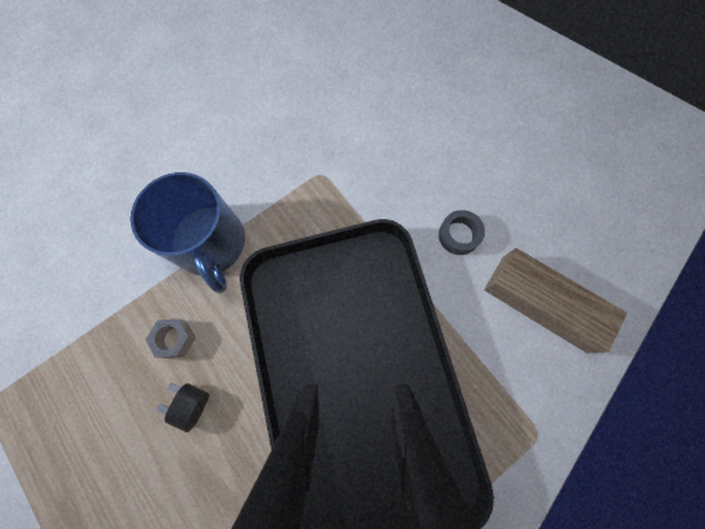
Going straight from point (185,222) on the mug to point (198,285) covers 3.1 inches.
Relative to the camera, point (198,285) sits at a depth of 16.5 inches.
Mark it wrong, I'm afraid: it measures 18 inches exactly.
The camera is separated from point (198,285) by 18 inches.
